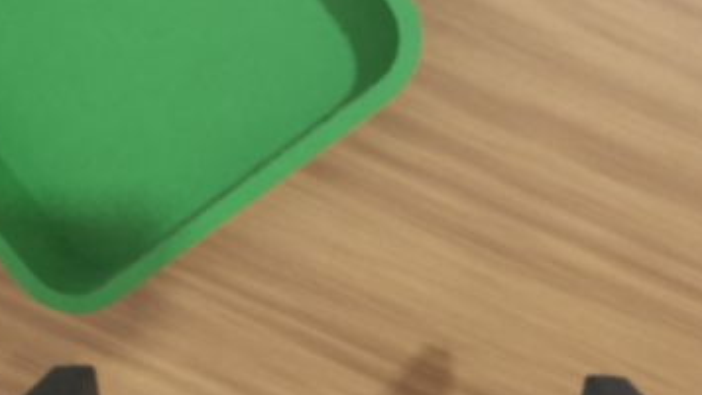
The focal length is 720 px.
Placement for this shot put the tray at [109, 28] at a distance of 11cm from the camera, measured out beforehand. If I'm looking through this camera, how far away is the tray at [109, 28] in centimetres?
11 cm
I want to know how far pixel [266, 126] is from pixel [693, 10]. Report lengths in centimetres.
around 6.6 cm
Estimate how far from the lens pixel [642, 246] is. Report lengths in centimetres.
around 11.3 cm
